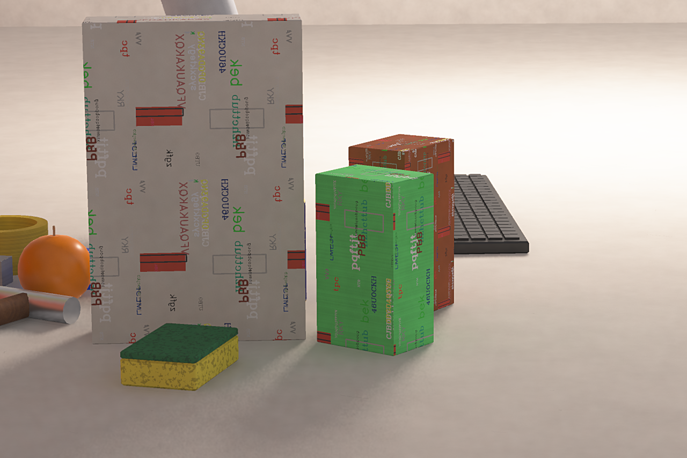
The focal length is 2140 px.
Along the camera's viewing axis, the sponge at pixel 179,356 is 184 cm out.
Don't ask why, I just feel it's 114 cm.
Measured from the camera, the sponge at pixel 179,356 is 184 cm away.
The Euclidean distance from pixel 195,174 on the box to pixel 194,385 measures 23 cm.
